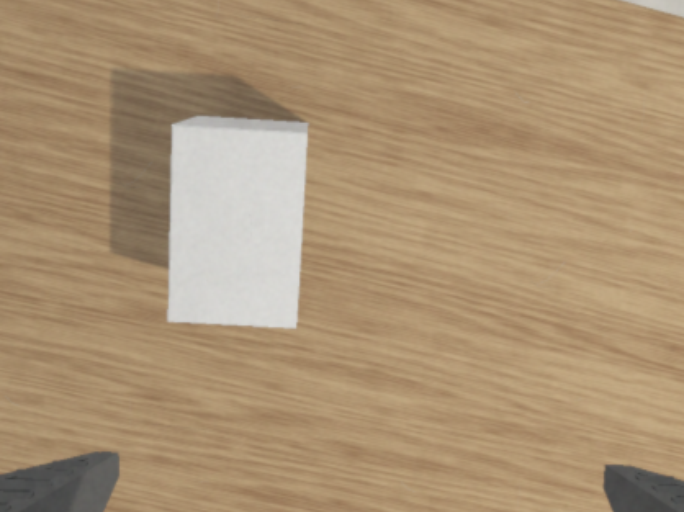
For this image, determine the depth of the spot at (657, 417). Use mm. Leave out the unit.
489
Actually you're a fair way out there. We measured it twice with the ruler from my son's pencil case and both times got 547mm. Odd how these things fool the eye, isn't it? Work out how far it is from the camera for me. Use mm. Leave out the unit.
547
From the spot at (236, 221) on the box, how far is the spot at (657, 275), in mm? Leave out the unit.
289
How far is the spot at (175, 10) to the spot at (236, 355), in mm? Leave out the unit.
223
